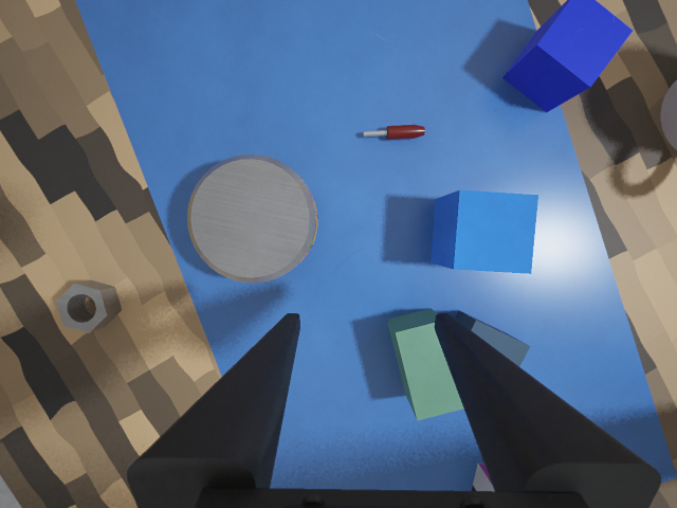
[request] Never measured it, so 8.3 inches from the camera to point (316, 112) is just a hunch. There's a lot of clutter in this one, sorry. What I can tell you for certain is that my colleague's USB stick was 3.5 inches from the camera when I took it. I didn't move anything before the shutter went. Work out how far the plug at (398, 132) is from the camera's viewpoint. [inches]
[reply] Roughly 9.5 inches.
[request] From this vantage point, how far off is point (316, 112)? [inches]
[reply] Roughly 9.8 inches.
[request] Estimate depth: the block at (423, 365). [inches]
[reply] Roughly 8.8 inches.
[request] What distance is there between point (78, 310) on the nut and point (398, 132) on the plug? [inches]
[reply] Roughly 10.6 inches.
